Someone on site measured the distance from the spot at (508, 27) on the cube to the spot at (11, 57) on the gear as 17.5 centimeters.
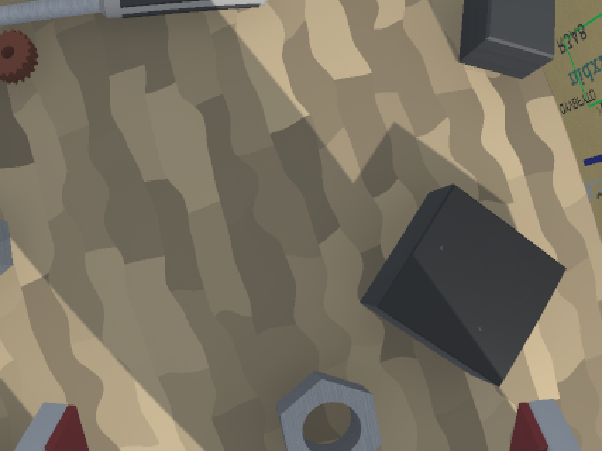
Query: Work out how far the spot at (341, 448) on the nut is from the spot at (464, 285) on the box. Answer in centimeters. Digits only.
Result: 6.9
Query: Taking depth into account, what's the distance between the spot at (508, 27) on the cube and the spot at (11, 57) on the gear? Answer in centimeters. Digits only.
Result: 17.5
